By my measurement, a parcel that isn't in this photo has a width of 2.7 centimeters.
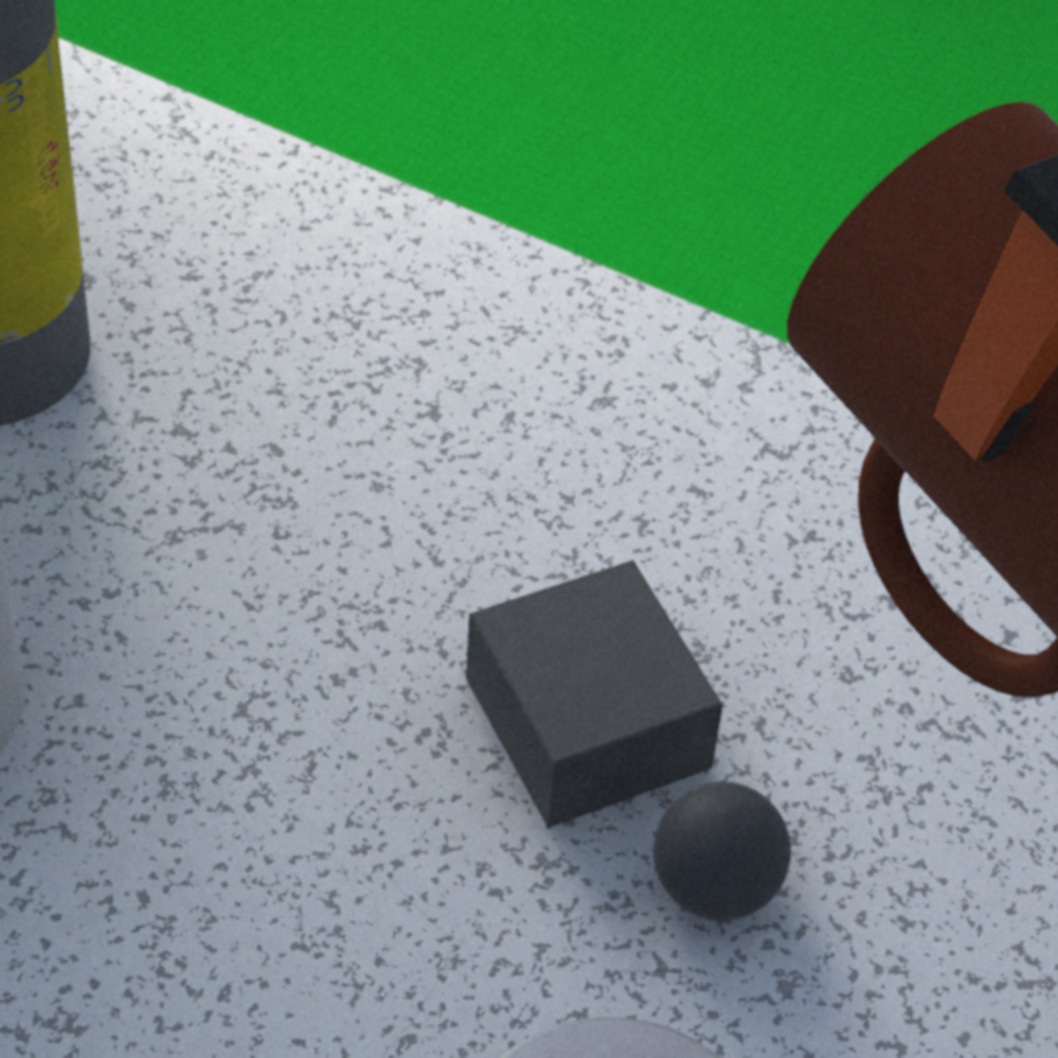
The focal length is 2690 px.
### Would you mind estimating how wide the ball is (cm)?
Around 4.1 centimeters.

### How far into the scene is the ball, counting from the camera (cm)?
Around 81 centimeters.

